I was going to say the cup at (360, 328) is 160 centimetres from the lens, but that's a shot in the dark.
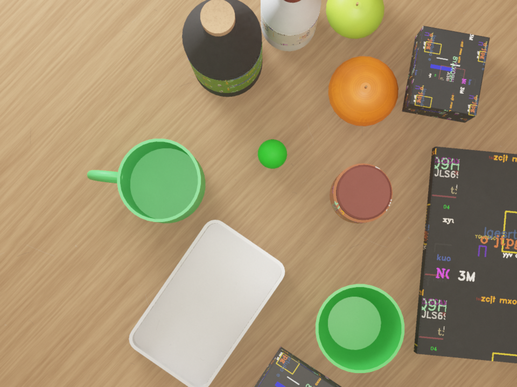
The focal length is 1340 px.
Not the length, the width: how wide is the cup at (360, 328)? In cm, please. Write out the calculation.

Depth ≈ 136.0 cm
Opposite edges: (315, 328), (404, 328)
Size in pixels = 404 - 315 = 89 px
True size = depth * size in pixels / focal length = 136.0 * 89 / 1340 = 9.0 cm
